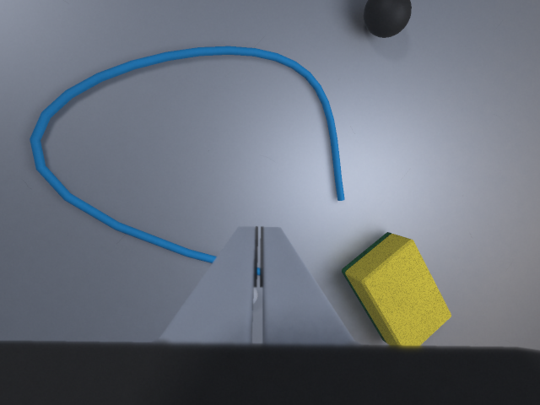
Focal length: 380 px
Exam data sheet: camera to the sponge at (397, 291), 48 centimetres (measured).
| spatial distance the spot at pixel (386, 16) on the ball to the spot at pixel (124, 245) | 39 centimetres |
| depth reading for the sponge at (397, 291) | 48 centimetres |
